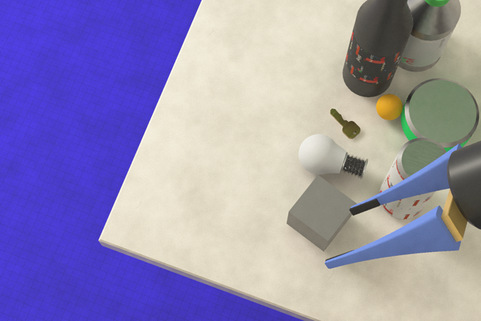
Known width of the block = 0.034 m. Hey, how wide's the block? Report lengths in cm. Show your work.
Actual size = 3.4 cm (your figure)
No estimate is needed, so the answer is 3.4 cm.
